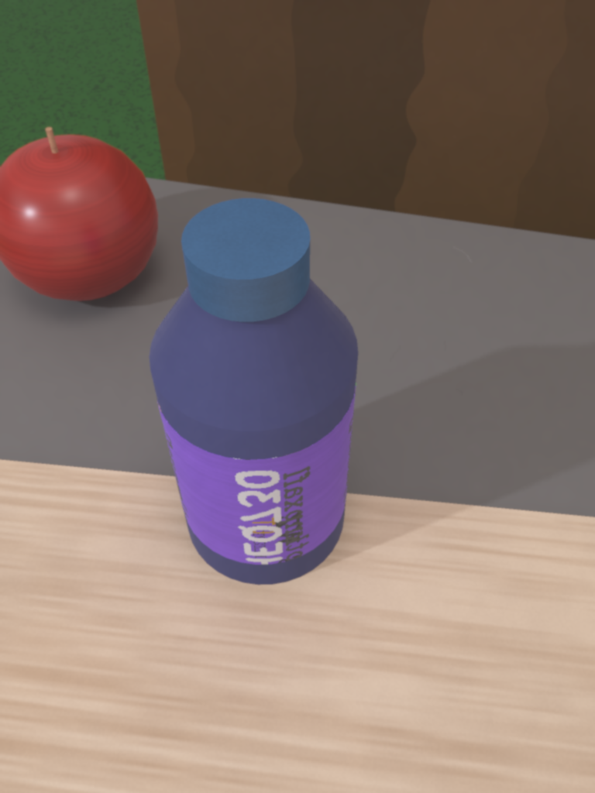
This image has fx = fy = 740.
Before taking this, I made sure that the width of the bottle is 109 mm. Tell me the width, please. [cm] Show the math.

Actual size = 10.9 cm (given)
No estimate is needed, so the answer is 10.9 cm.
